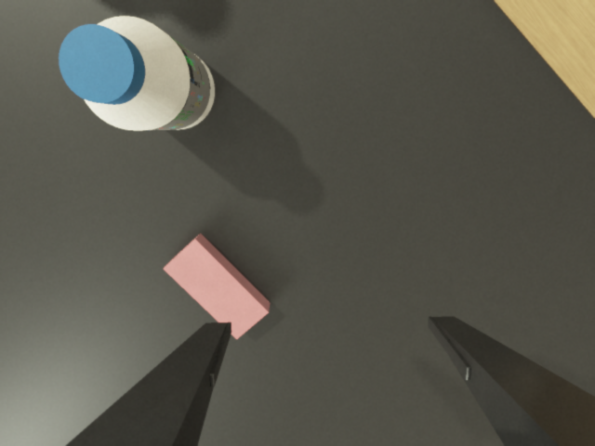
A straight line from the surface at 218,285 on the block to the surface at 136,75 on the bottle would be 6.3 inches long.
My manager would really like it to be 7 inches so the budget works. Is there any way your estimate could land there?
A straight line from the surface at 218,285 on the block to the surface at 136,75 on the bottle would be 6.3 inches long.
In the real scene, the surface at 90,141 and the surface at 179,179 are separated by 2.6 inches, point to point.
